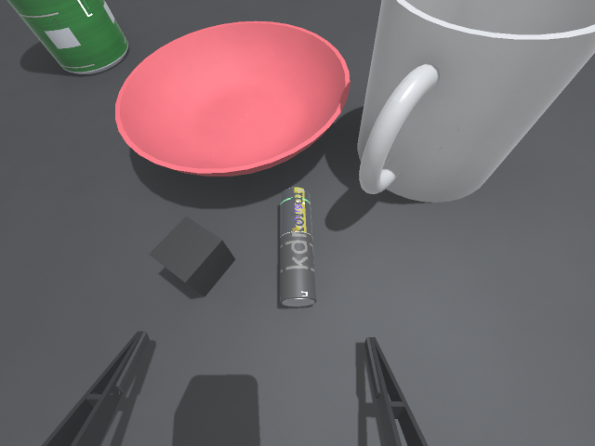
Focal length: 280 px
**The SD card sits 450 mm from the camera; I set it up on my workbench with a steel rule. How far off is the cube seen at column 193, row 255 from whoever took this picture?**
That's 137 mm.

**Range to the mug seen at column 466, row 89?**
The depth is 110 mm.

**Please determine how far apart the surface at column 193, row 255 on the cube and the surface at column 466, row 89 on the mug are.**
Around 138 mm, point to point.

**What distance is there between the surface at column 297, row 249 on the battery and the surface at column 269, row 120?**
They're about 117 mm apart.

